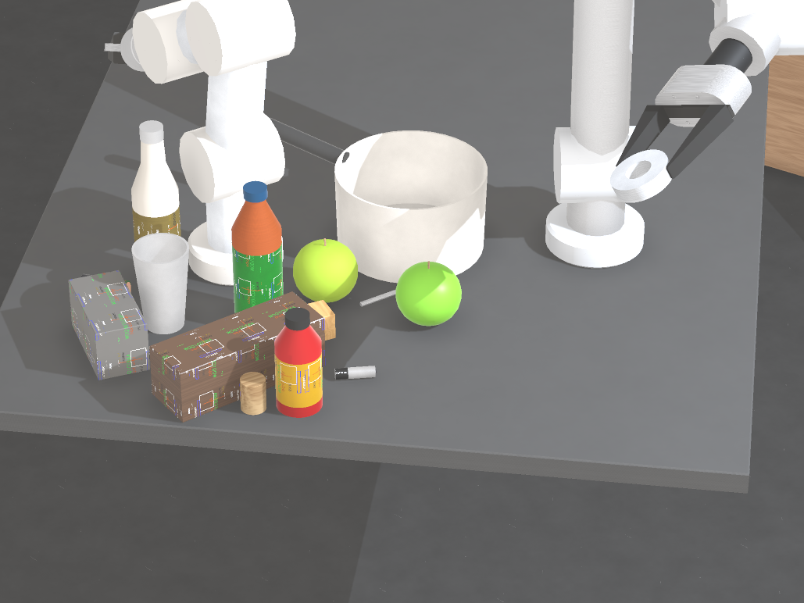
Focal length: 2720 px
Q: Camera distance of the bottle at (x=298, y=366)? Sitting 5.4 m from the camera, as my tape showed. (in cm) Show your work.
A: Depth = 540.0 cm (from the question)
No estimate is needed, so the answer is 540.0 cm.
